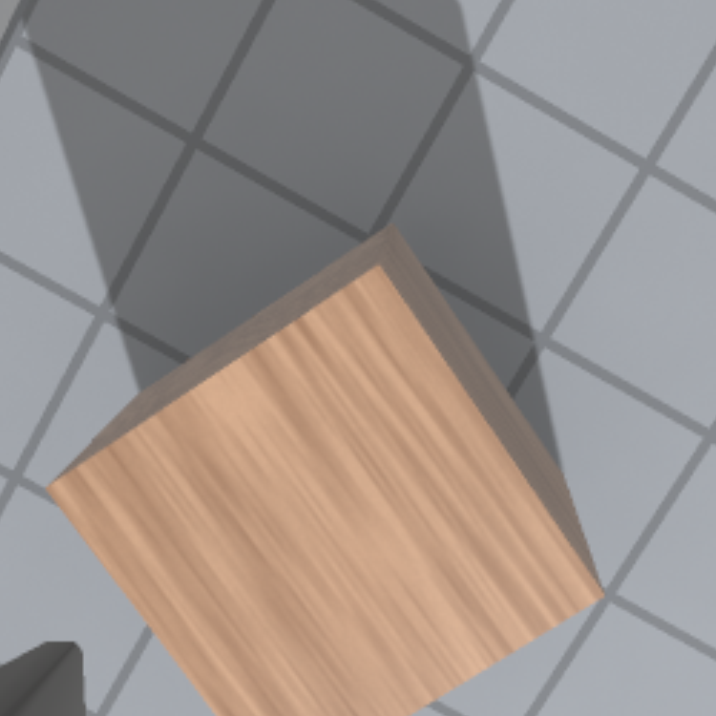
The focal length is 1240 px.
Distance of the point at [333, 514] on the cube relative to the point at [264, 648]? about 21 mm
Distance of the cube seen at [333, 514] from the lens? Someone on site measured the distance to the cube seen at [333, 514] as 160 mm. 160 mm
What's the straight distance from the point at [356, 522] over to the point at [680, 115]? about 88 mm
